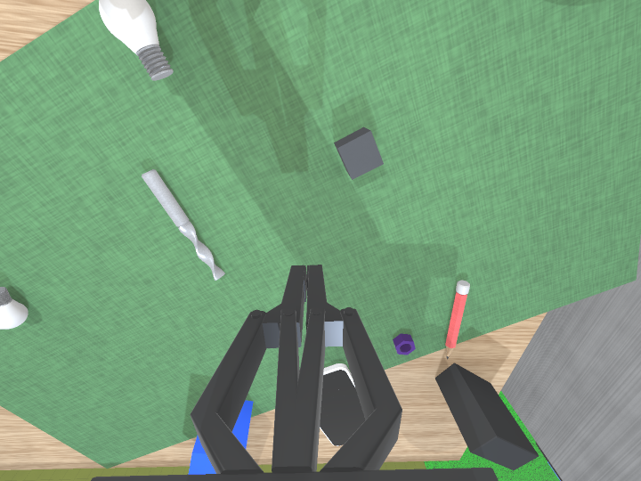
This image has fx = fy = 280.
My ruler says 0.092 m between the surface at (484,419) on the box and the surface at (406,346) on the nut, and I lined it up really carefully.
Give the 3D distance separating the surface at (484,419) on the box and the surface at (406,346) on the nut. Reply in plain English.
It comes to 0.092 m.
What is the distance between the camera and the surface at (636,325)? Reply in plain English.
The camera is 0.349 m from the surface at (636,325).
